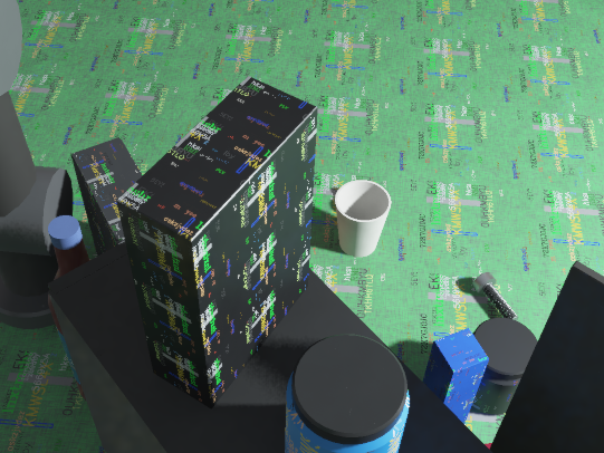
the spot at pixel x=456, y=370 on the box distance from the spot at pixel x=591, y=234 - 0.46 meters.
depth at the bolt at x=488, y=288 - 1.14 meters.
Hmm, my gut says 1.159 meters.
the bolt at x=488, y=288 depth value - 1.14 meters.
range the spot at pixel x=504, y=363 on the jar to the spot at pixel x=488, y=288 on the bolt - 0.179 meters.
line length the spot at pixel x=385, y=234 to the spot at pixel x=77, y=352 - 0.553 meters.
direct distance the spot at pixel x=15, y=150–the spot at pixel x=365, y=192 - 0.478 meters.
